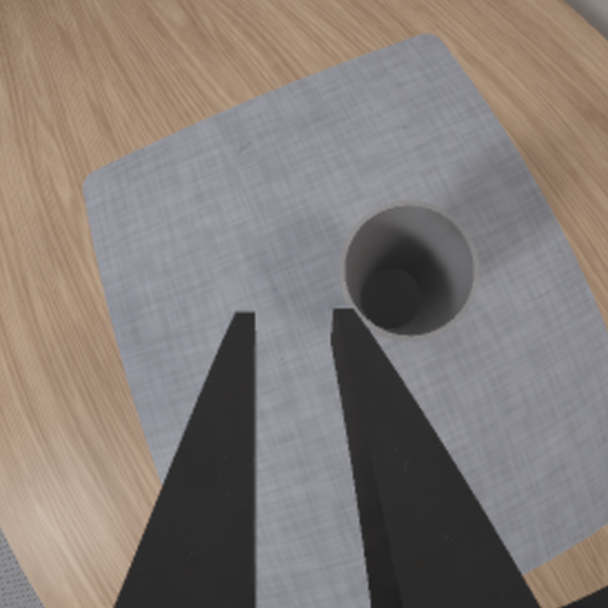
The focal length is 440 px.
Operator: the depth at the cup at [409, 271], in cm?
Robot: Estimated at 31.7 cm.
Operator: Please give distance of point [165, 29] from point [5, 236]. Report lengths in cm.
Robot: About 27.7 cm, straight-line.
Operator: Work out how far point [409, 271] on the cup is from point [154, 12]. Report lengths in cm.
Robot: ~38.7 cm
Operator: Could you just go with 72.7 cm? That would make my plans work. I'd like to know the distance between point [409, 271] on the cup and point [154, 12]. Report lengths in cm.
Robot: I get 38.7 cm.
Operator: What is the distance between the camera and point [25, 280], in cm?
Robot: About 35.7 cm.
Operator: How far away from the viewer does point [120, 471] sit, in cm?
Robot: Somewhere near 32.6 cm.
